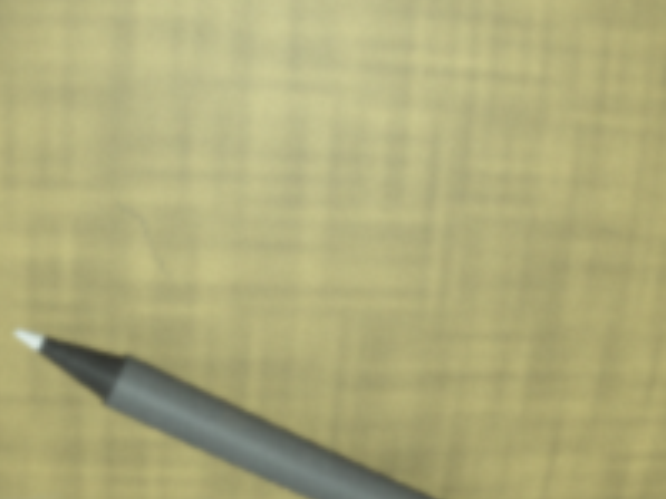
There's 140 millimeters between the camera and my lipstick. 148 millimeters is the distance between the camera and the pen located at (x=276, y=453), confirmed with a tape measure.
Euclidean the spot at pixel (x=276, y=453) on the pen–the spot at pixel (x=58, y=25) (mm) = 75
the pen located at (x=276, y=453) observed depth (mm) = 148
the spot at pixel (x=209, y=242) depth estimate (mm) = 147
